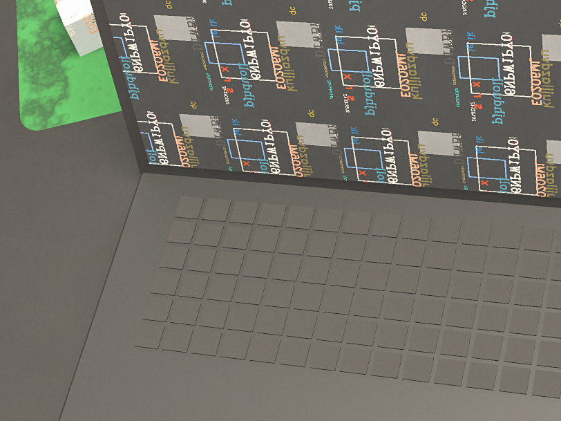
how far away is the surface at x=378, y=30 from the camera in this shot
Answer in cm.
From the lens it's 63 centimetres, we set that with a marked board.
63 centimetres
